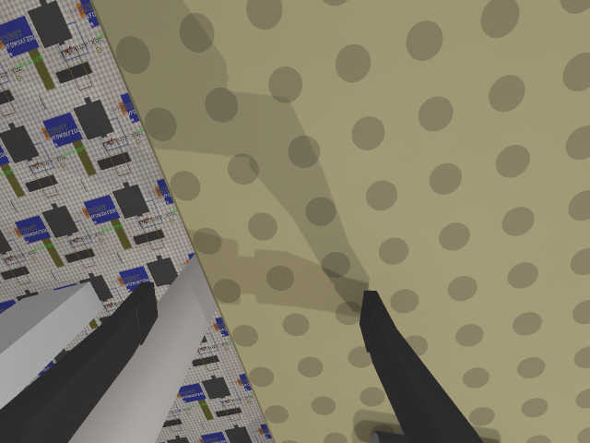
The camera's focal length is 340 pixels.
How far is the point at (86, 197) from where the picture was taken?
1082 mm.

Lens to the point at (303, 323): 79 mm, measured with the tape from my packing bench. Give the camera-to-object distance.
79 mm.

